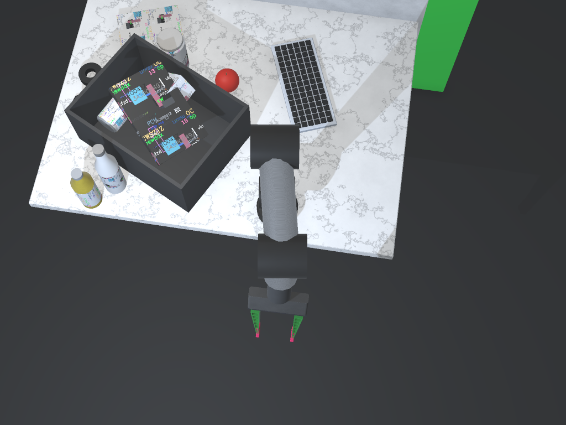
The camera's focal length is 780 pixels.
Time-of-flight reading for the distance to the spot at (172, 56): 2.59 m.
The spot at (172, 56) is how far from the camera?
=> 2.59 m.
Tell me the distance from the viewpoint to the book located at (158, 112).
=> 2.41 m.
